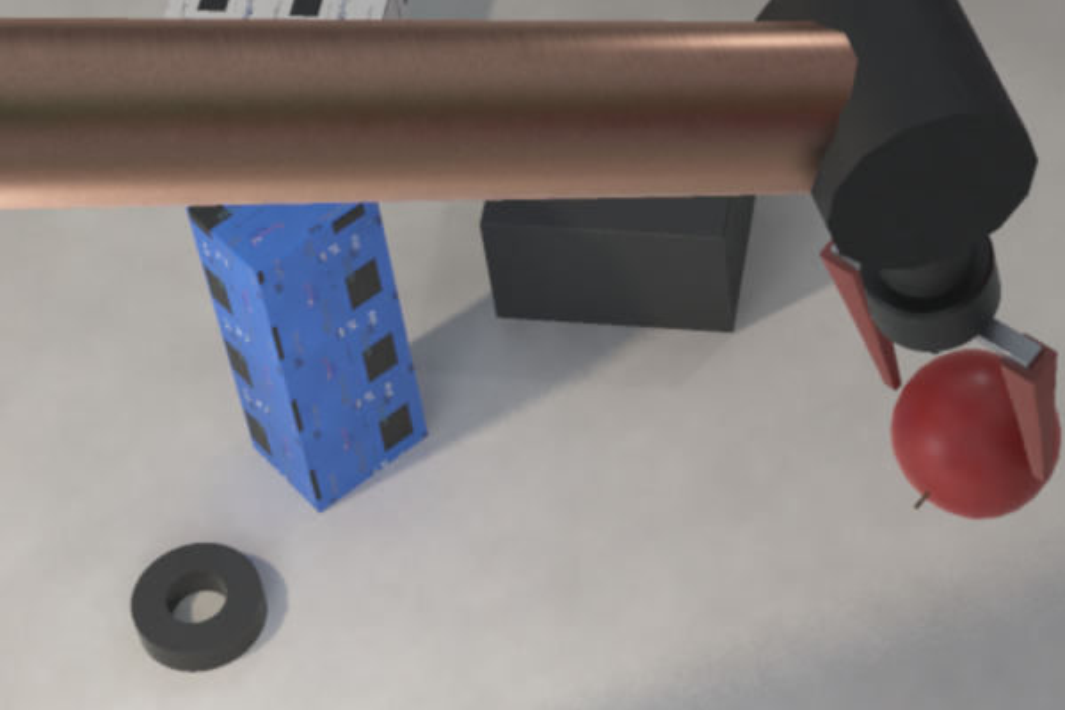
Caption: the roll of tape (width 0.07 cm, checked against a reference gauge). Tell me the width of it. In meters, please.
I think there's been a mix-up: it looks like 0.07 meters, not 0.07 cm.
